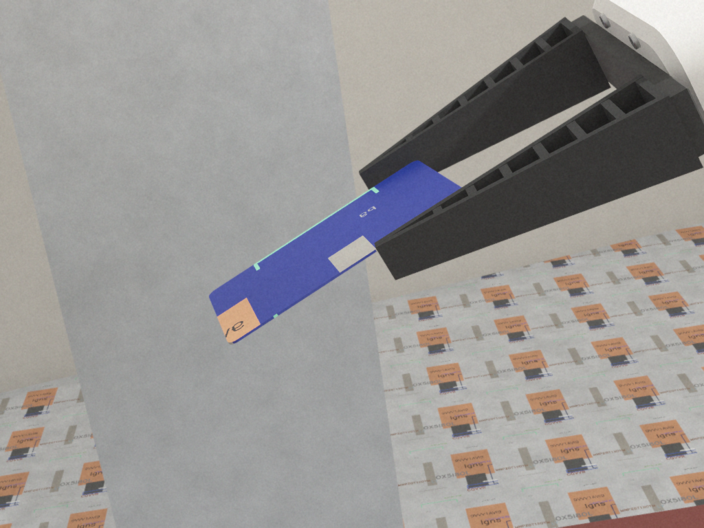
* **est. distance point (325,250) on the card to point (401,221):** 2.9 cm.
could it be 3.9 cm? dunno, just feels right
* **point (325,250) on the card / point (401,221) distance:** 2.9 cm.
